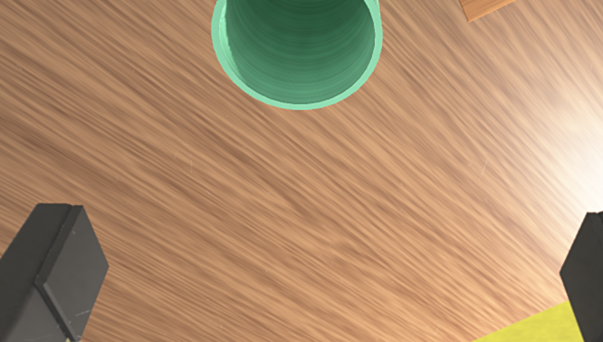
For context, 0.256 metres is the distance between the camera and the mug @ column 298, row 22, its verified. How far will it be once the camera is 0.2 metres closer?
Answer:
0.056 metres.
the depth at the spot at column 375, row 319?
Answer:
0.466 metres.
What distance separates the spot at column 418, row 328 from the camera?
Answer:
0.473 metres.
